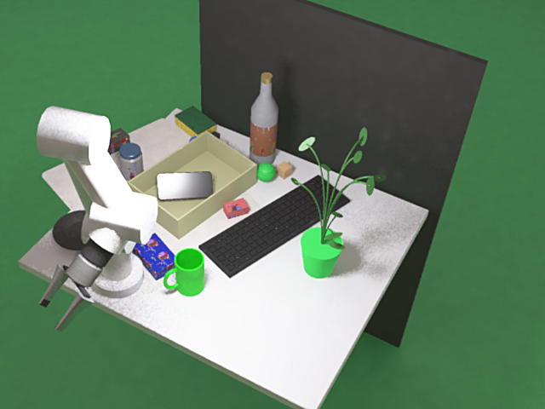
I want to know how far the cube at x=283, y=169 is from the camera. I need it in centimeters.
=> 219 centimetres
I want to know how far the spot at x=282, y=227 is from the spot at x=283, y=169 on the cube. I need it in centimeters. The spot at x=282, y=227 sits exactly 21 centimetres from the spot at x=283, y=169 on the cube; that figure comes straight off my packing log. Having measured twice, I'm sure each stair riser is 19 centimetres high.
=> 21 centimetres
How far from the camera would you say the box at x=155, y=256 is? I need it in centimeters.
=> 194 centimetres
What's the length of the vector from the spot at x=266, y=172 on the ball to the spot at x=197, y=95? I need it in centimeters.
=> 183 centimetres
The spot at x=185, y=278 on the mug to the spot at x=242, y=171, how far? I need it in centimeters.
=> 46 centimetres
